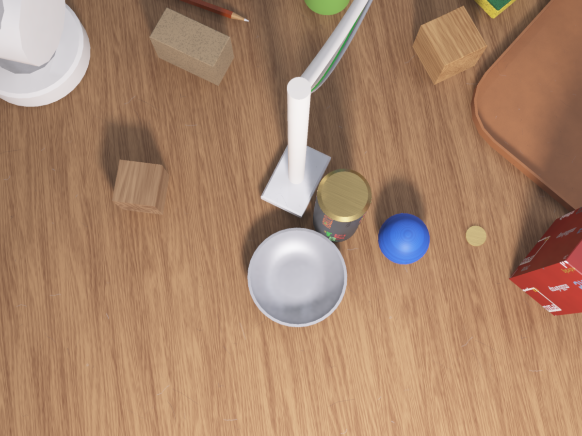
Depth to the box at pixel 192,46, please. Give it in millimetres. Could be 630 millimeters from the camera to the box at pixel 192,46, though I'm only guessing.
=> 751
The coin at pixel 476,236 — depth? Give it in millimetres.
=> 764
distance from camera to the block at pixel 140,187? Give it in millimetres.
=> 729
